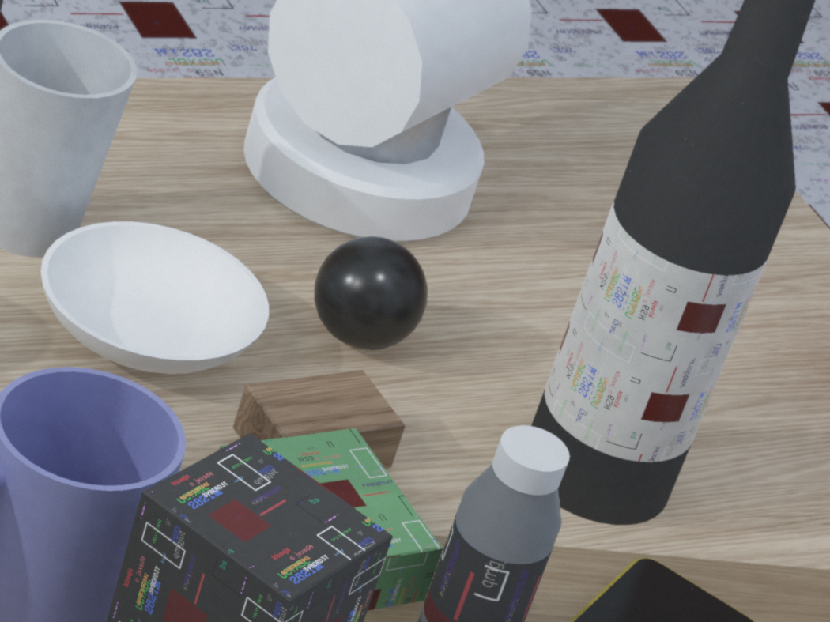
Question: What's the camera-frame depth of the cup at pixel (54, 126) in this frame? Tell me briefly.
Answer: 1284 millimeters or so.

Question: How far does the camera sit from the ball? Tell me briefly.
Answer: Close to 1318 millimeters.

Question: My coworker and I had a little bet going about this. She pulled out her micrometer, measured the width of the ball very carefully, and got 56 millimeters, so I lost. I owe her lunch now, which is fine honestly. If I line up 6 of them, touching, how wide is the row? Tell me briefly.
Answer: That comes to 336 millimeters.

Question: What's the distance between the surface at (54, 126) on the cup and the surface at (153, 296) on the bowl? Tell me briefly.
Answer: It comes to 103 millimeters.

